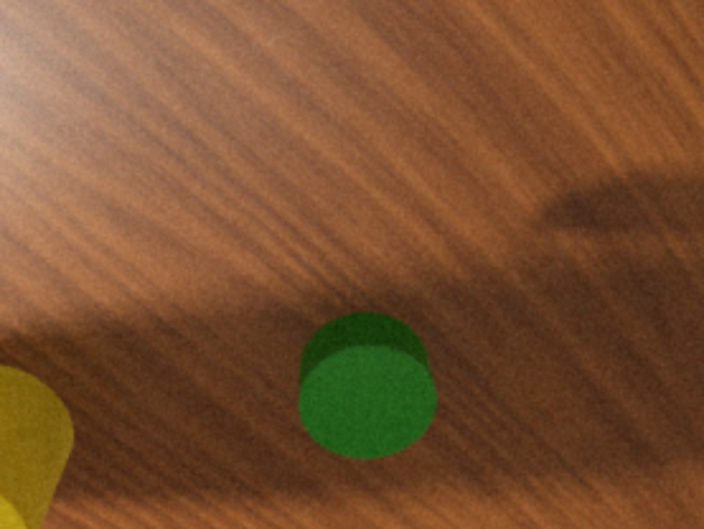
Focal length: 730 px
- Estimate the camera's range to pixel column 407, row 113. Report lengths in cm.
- 20.3 centimetres, roughly.
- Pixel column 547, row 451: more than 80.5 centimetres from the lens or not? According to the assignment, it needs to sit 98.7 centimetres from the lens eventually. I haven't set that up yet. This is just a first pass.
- Nope.
